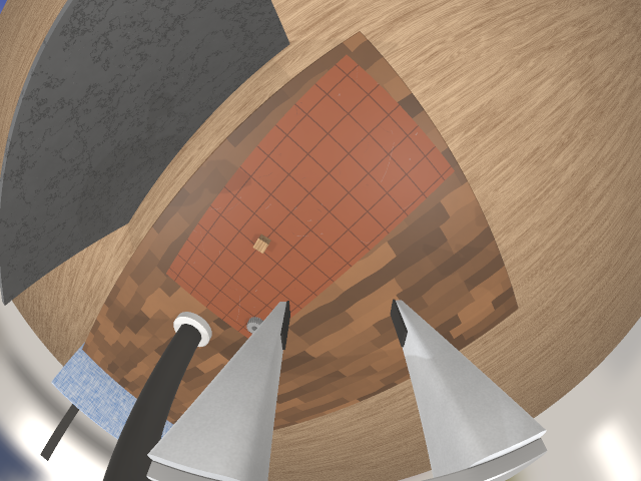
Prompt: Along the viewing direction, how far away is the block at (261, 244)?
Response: Approx. 40.1cm.

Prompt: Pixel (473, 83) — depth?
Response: Approx. 89.7cm.

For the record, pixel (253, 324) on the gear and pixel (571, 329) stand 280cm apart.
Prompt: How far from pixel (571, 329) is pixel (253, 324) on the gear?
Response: 280cm.

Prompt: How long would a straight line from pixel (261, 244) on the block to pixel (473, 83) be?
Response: Approx. 120.8cm.

